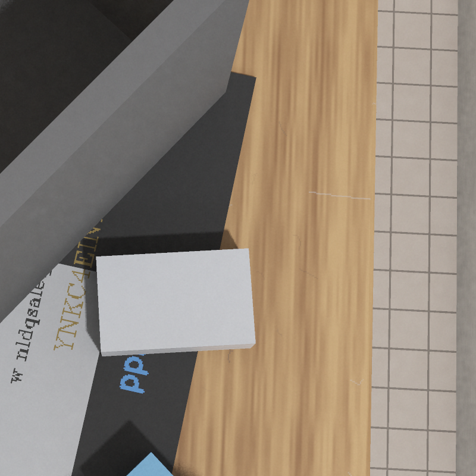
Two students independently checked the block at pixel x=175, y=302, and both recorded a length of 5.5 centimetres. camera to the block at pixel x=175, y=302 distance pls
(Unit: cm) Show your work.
Physical size = 5.5 cm (your figure)
Edges: (98, 306), (252, 298)
Size in the image = sqrt((252 - 98)**2 + (306 - 298)**2) = 154 px
Focal length ~ 1190 px
Distance from the camera = focal length * physical size / size in the image = 1190 * 5.5 / 154 = 42.5 cm
